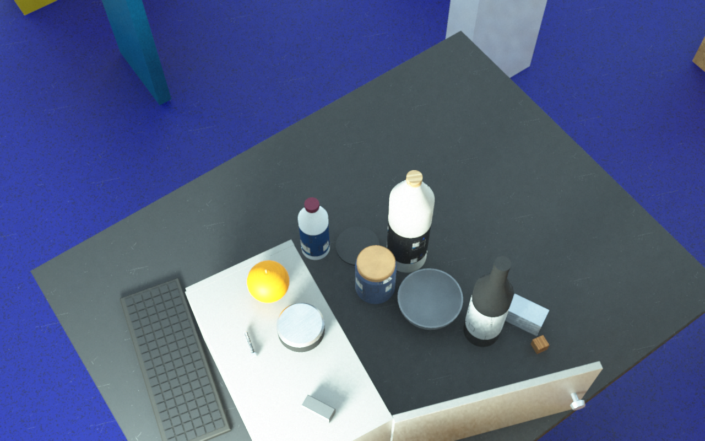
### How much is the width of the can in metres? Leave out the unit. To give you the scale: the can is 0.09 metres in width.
0.09

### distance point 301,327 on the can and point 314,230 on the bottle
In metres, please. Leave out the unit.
0.32

